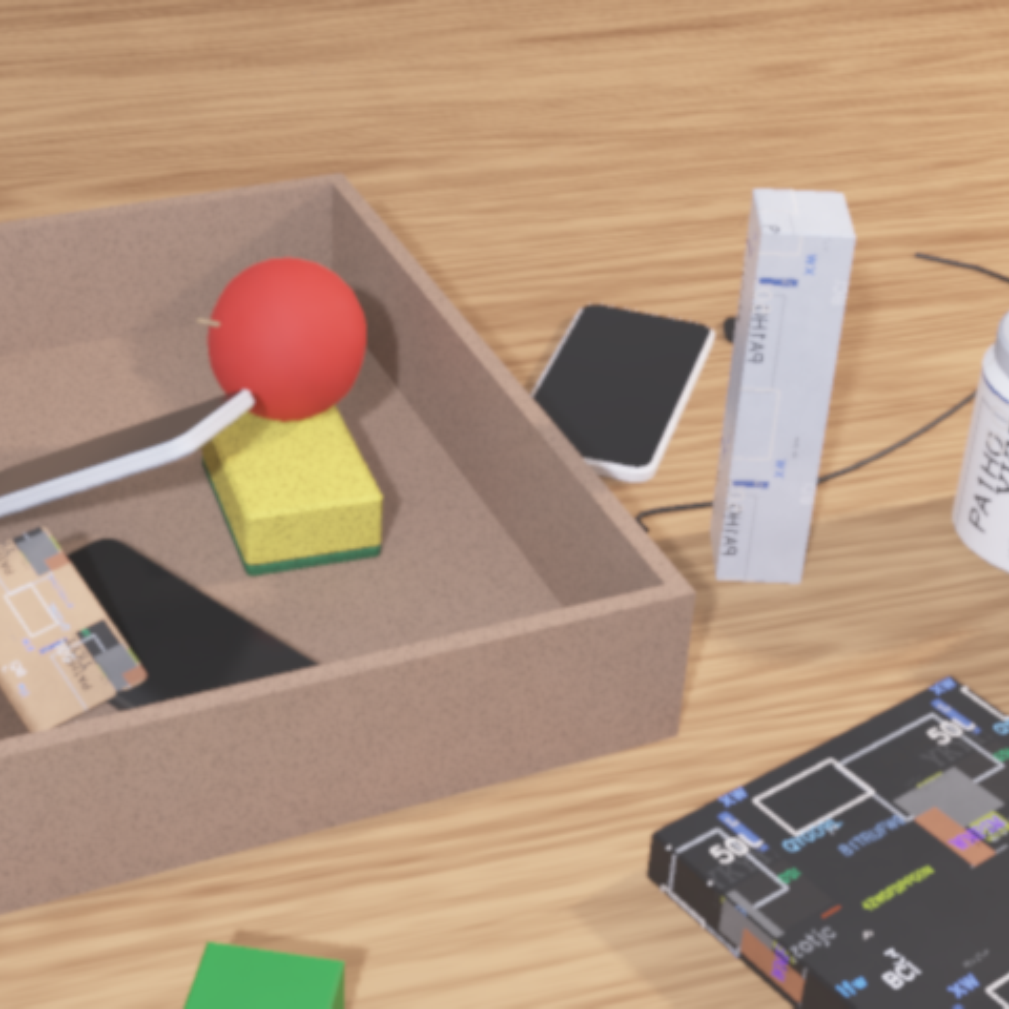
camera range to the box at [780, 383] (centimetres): 93
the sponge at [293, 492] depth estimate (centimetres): 96.4
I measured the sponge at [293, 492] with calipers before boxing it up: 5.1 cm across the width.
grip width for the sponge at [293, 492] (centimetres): 5.1
